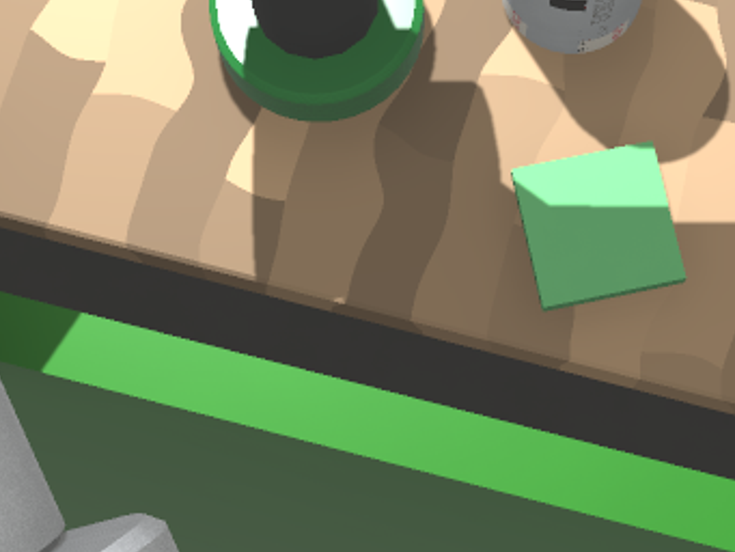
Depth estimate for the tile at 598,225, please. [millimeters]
Somewhere near 948mm.

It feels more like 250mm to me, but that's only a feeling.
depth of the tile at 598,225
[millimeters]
It's roughly 948mm from the lens.

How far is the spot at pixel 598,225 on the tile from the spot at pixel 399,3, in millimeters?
Roughly 139mm.

